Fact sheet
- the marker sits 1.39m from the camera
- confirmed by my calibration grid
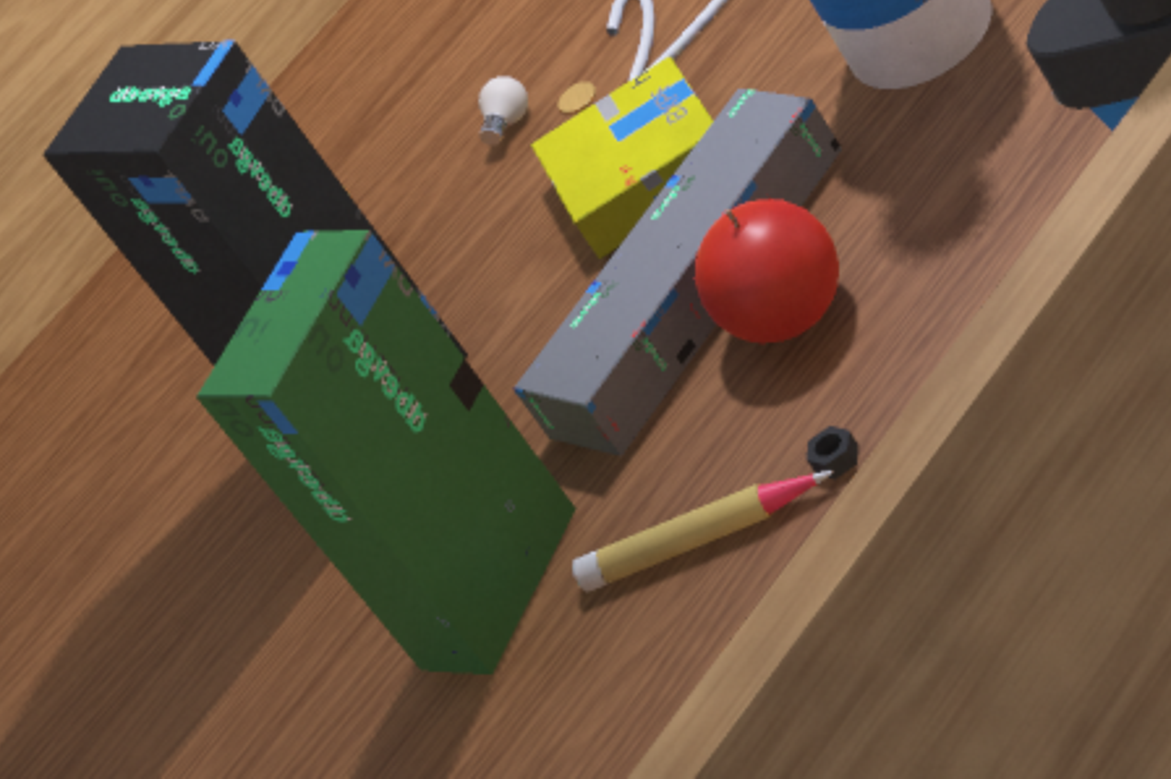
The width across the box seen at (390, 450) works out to 0.1m.
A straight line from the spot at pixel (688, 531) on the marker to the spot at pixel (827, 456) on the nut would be 0.07m long.
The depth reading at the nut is 1.39m.
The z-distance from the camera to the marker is 1.39m.
